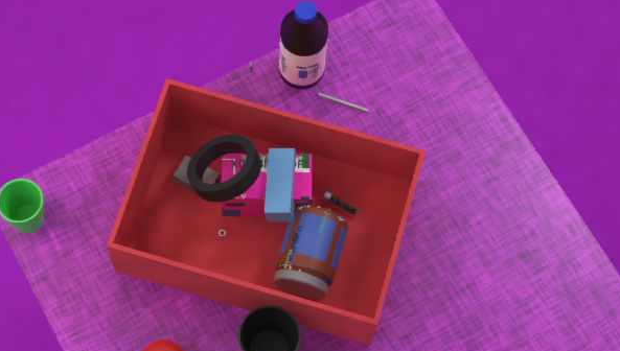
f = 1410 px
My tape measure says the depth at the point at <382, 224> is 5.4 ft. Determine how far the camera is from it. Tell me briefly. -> According to the information above, 5.4 ft.
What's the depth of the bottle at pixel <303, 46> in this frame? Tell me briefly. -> It's 5.2 ft away.
